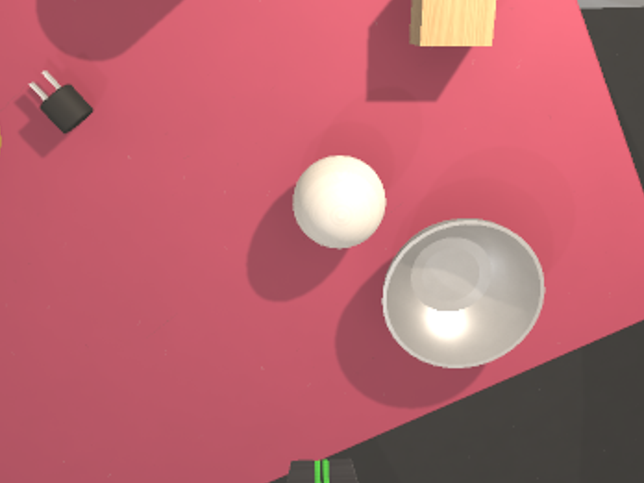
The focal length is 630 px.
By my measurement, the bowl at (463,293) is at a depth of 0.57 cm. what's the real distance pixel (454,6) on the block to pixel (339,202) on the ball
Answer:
14.3 cm
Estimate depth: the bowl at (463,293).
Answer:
It looks closer to 51.2 cm, so I'd double-check that 0.57 cm.
